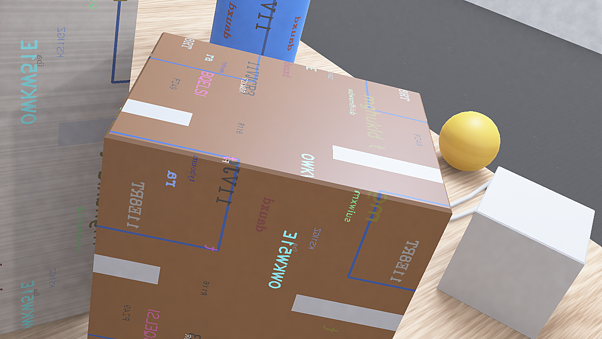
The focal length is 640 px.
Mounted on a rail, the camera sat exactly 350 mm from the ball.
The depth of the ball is 350 mm.
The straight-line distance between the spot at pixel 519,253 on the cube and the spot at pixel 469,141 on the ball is 107 mm.
